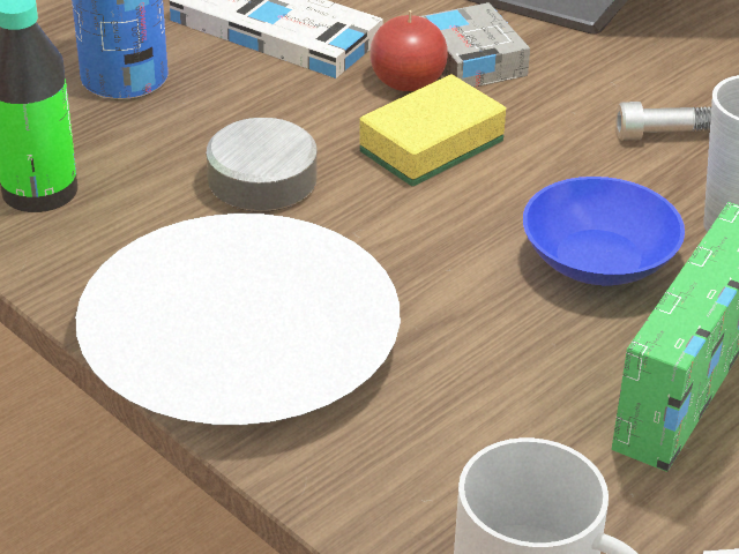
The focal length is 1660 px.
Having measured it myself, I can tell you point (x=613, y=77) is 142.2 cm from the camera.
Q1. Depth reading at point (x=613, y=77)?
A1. 142.2 cm.

